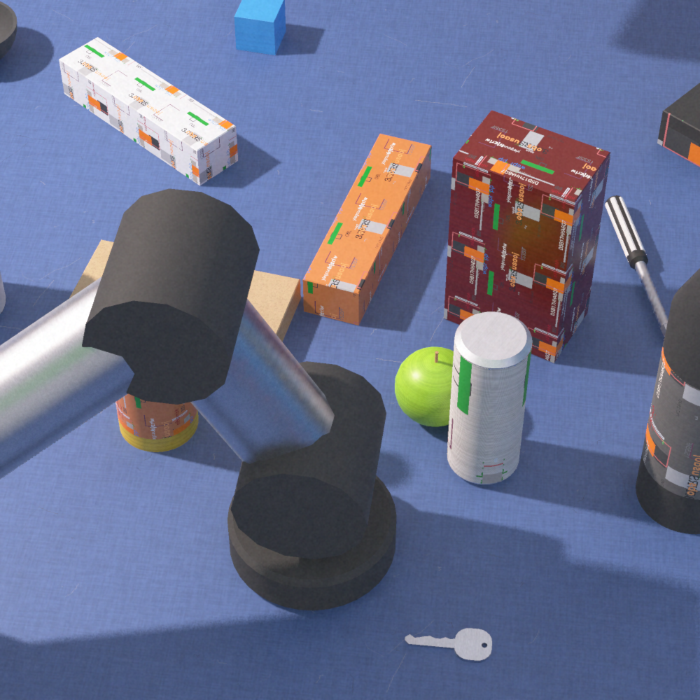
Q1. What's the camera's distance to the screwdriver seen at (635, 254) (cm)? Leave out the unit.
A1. 139.3

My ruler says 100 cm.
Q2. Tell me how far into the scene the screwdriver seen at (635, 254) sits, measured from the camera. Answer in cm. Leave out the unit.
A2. 100

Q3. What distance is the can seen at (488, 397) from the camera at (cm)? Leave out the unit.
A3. 84.4

